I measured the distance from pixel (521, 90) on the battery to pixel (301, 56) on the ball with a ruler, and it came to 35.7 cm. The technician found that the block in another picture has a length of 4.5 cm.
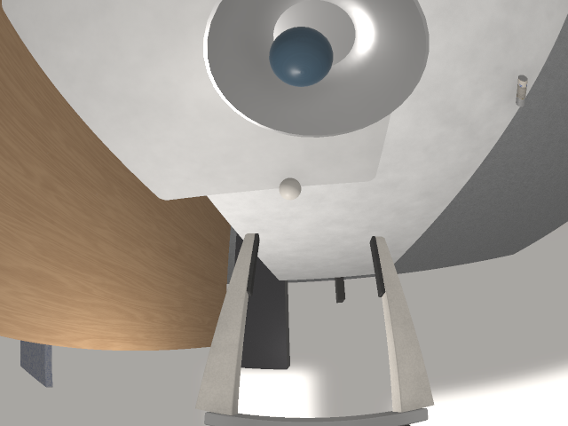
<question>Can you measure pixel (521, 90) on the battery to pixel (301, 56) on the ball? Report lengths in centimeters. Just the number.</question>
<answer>35.7</answer>
